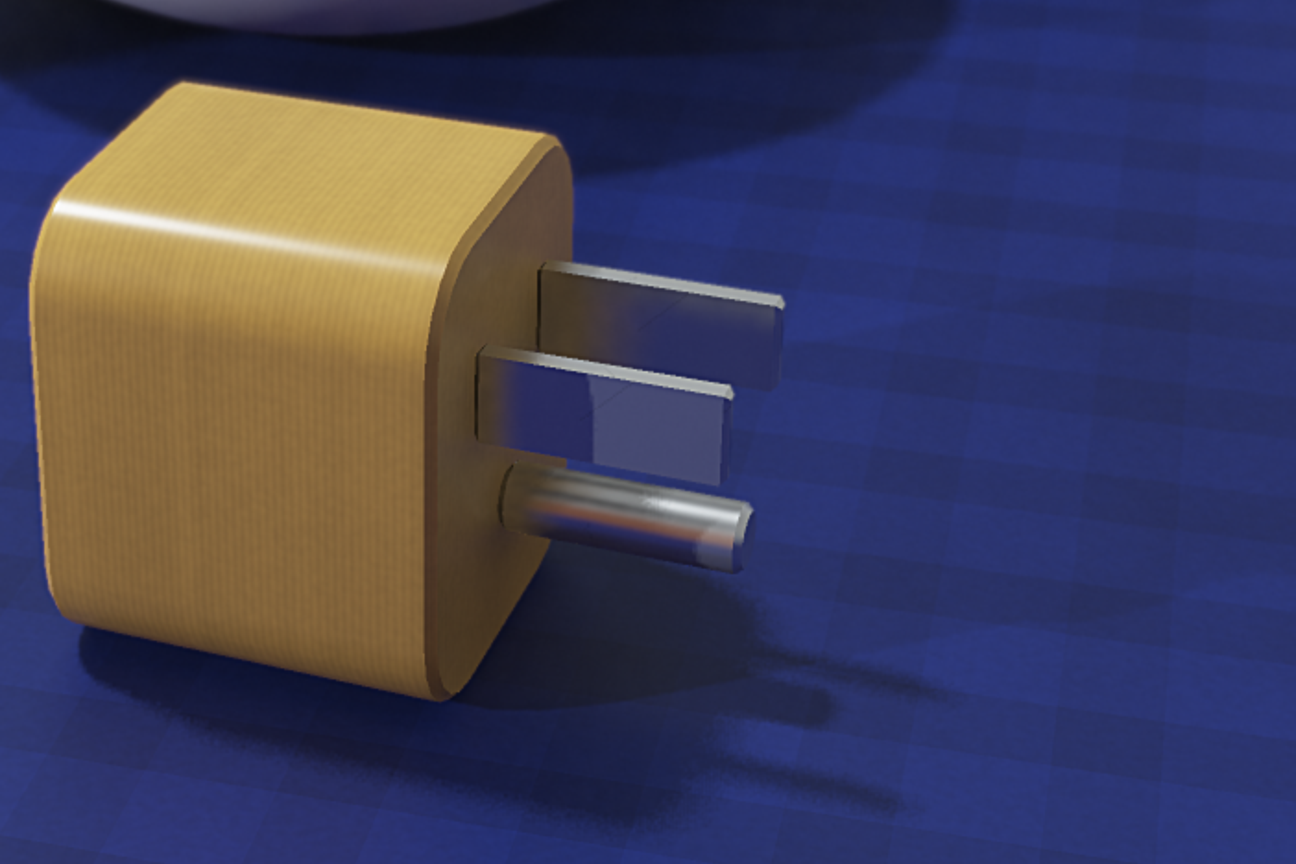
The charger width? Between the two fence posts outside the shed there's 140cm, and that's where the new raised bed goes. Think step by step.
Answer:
Distance from the camera ≈ 19.3 cm
Edges: (33, 352), (729, 451)
Apparent size = √((729 - 33)² + (451 - 352)²) = 703 px
Focal length ≈ 3080 px
Actual size = distance from the camera × apparent size / focal length = 19.3 × 703 / 3080 = 4.4 cm
